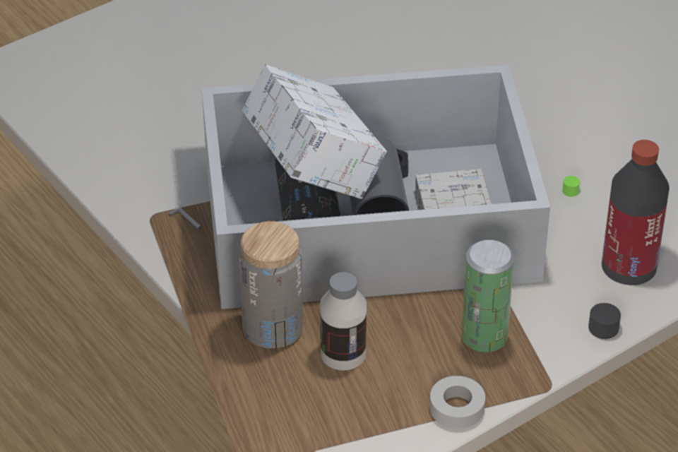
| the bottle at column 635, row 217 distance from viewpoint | 2.22 m |
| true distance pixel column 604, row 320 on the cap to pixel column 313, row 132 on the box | 0.4 m |
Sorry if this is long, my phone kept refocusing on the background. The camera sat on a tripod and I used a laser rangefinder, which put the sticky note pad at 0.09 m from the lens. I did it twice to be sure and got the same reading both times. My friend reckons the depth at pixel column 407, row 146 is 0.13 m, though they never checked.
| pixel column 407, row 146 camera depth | 2.46 m |
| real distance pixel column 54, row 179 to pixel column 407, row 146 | 0.45 m |
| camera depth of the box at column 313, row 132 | 2.19 m |
